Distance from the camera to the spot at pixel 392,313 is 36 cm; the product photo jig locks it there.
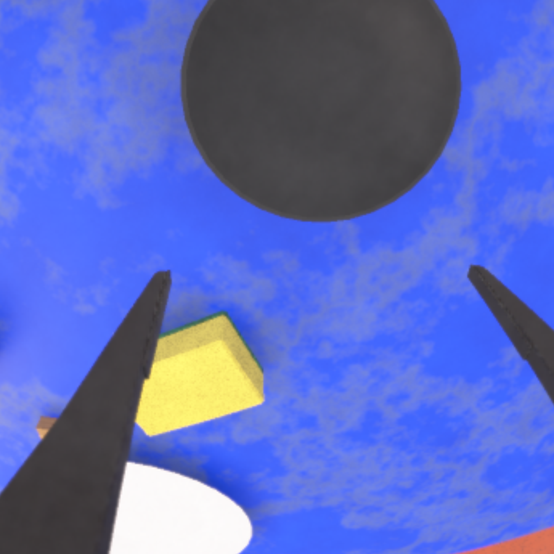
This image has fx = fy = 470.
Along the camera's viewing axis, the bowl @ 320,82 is 26.5 cm out.
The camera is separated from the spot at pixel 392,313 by 36 cm.
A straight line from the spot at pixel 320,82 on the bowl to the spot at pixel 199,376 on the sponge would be 21.8 cm long.
